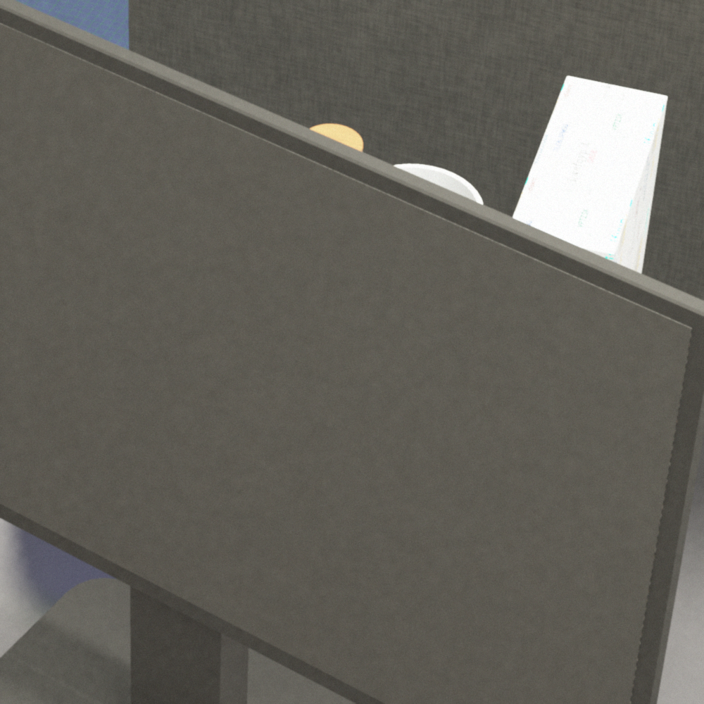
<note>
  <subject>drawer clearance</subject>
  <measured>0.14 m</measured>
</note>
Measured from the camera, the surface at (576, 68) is 2.07 m away.
